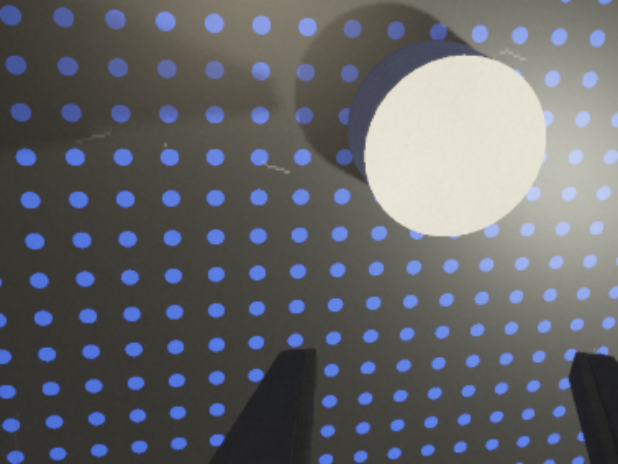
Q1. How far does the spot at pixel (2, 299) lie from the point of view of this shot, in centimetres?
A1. Relative to the camera, the spot at pixel (2, 299) sits at a depth of 18.8 centimetres.

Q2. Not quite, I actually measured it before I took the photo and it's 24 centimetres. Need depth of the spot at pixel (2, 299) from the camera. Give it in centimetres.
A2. Measured from the camera, the spot at pixel (2, 299) is 24 centimetres away.

